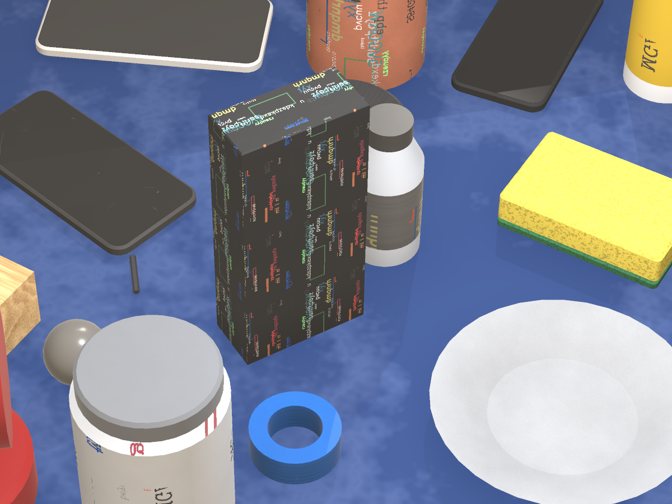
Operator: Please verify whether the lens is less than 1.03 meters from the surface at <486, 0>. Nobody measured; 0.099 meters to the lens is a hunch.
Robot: no
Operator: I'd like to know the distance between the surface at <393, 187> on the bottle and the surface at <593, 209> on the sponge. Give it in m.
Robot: 0.137 meters
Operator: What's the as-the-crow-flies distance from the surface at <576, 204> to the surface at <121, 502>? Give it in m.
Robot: 0.385 meters
